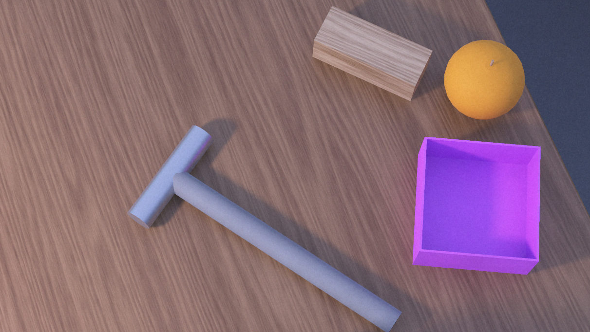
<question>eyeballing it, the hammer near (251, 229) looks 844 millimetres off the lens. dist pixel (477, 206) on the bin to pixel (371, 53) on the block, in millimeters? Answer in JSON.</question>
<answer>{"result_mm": 187}</answer>
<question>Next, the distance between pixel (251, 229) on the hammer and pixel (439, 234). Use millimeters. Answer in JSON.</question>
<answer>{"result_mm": 188}</answer>
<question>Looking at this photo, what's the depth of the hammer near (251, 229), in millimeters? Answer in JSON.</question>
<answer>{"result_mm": 1154}</answer>
